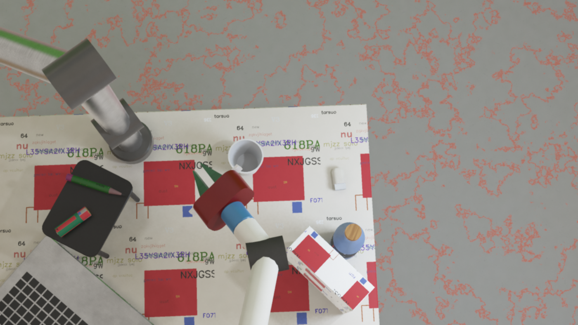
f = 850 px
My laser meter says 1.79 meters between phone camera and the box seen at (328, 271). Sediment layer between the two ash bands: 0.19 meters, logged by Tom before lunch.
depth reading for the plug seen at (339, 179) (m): 2.08
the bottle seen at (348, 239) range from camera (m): 1.82
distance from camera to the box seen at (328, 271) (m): 1.79
